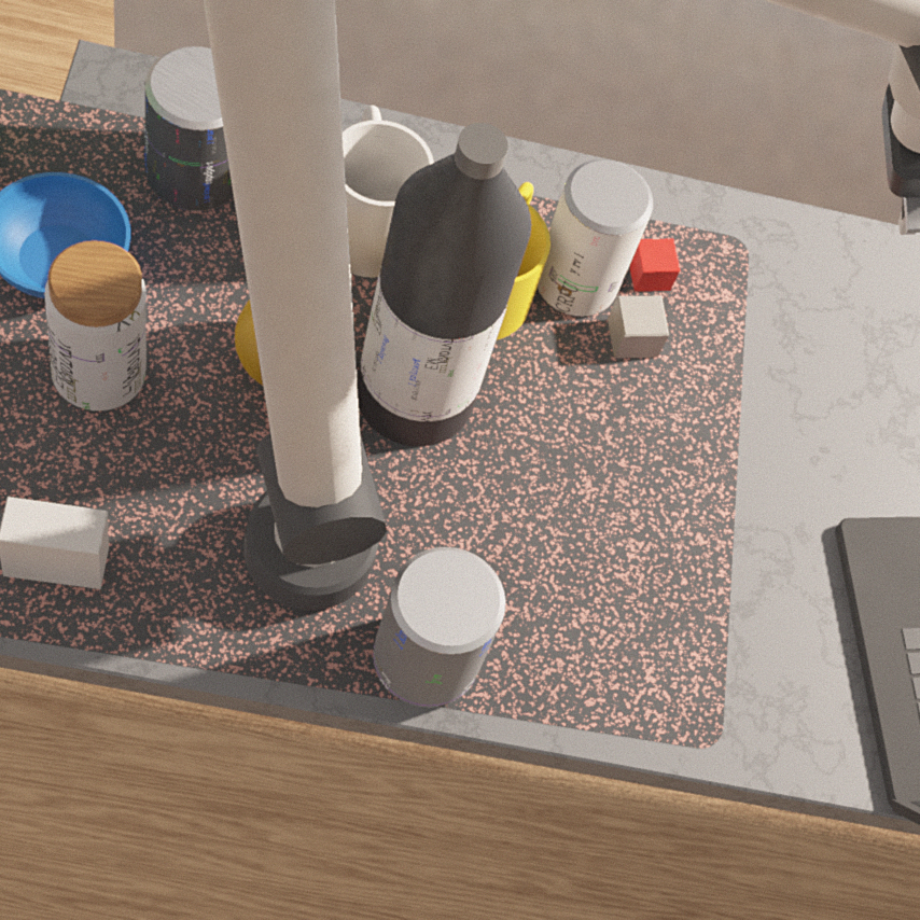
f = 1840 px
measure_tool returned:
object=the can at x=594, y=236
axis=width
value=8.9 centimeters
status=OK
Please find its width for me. No need to estimate: it's 8.9 centimeters.
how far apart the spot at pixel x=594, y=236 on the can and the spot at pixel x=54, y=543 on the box I get 60.3 centimeters.
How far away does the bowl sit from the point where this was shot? Depth: 188.8 centimeters.
